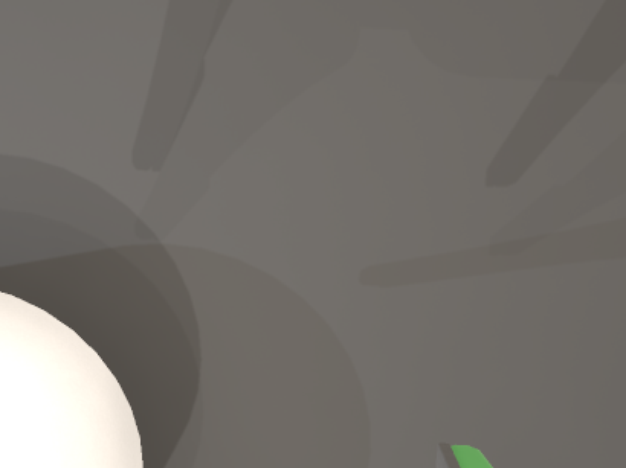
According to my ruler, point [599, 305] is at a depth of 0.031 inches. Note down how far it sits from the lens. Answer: About 6.7 inches, going by the photo. Is 0.031 inches a typo?
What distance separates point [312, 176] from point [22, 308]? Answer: about 3.2 inches
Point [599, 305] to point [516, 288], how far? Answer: about 0.9 inches
